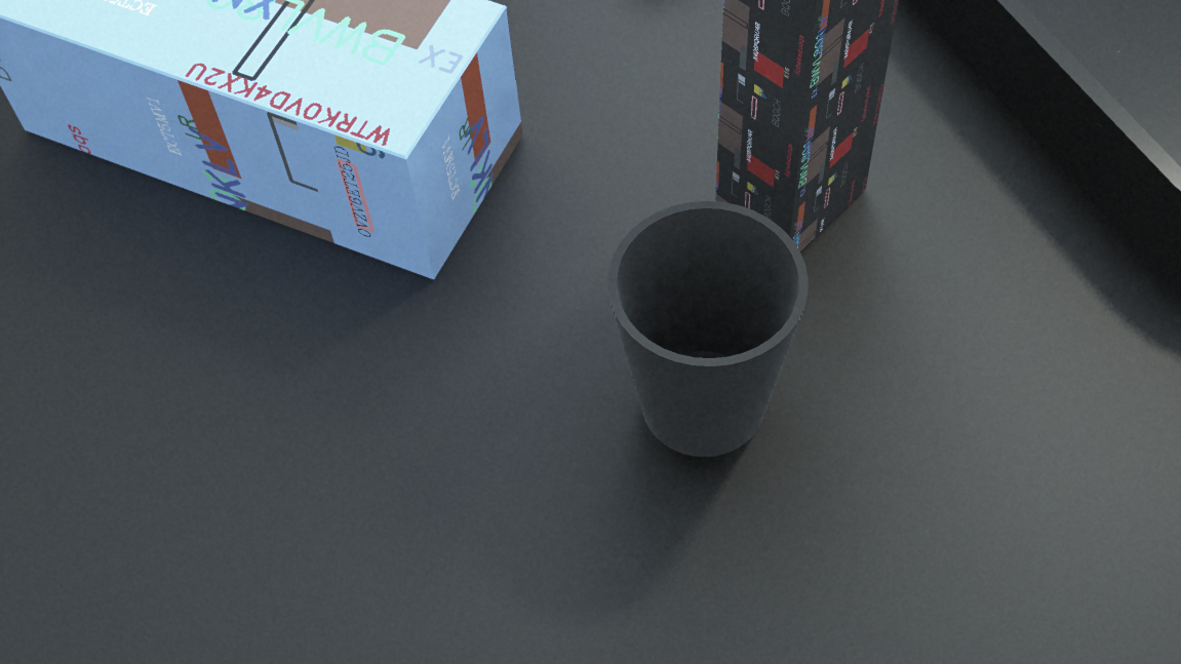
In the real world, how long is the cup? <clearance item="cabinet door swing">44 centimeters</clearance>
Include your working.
Depth ≈ 53.2 cm
Edge pixels: (652, 433), (737, 205)
Span in the image = √((737 − 652)² + (433 − 205)²) = 243 px
Focal length ≈ 1540 px
Physical span = depth × span in the image / focal length = 53.2 × 243 / 1540 = 8.4 cm
